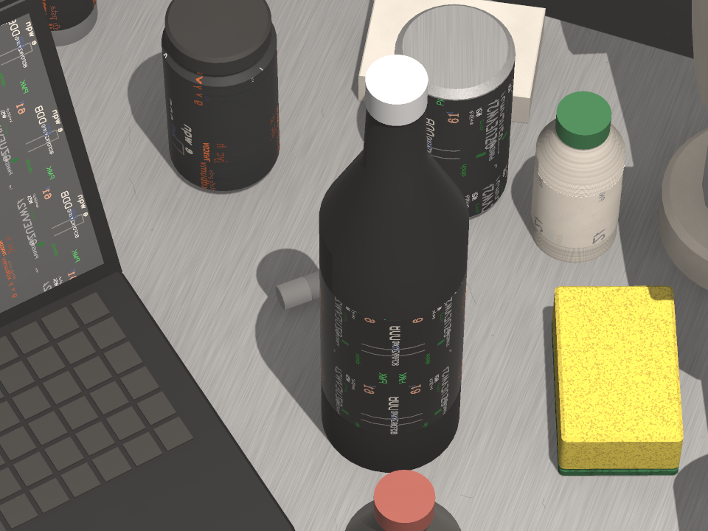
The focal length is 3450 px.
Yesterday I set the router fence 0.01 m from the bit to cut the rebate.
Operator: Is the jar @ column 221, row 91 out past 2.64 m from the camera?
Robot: no
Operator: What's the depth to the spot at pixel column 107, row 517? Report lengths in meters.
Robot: about 1.84 m
